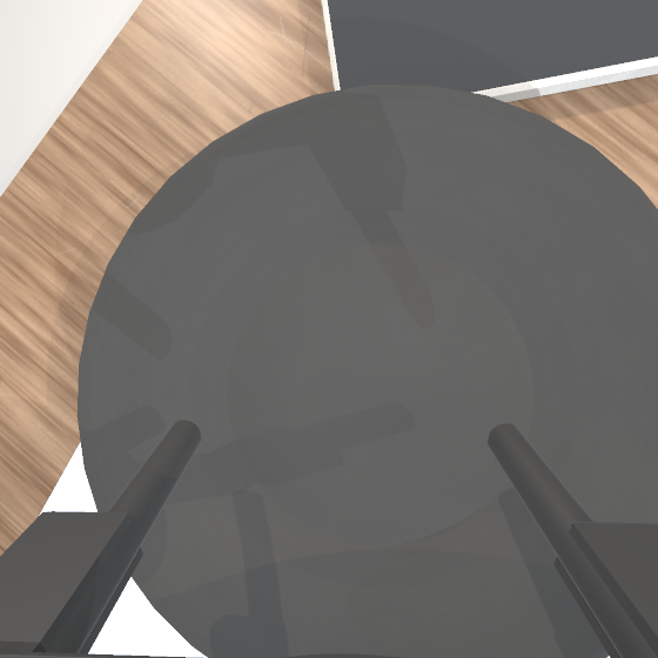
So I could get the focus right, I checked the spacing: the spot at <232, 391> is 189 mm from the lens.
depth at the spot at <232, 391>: 189 mm
